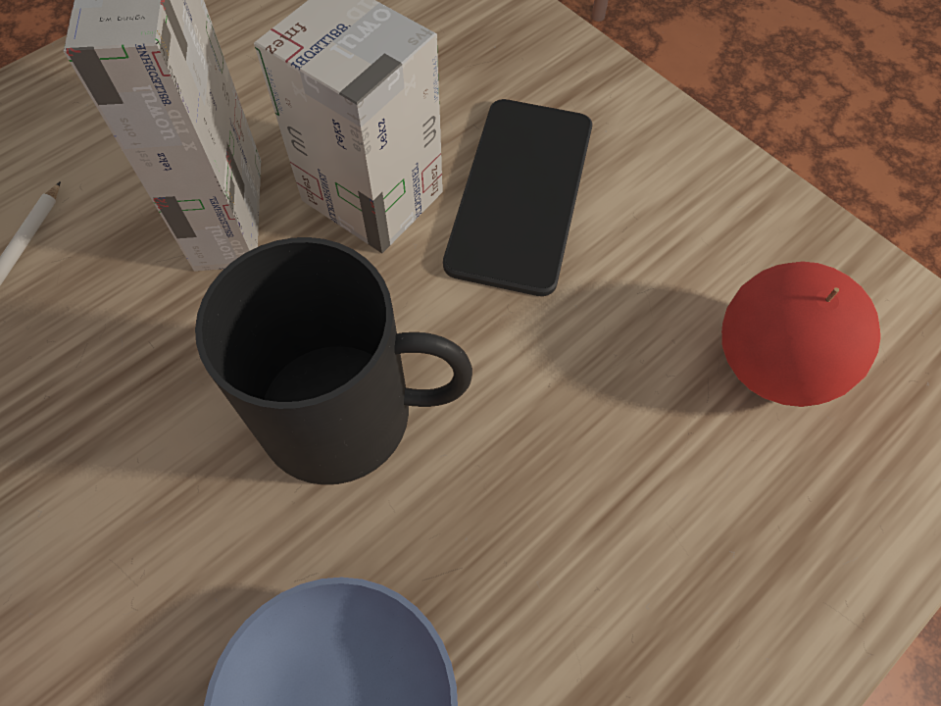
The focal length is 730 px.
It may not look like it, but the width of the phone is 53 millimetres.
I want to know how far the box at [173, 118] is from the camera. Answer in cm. 25.5 centimeters
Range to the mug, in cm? 31.5 centimeters
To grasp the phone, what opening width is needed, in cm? 5.3 centimeters
